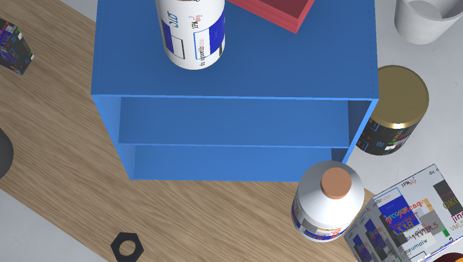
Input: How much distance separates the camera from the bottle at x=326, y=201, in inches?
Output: 31.8
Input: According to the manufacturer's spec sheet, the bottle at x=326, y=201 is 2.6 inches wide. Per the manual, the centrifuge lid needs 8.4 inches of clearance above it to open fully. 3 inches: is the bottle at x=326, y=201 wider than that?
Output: no
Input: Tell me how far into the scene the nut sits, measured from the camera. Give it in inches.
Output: 35
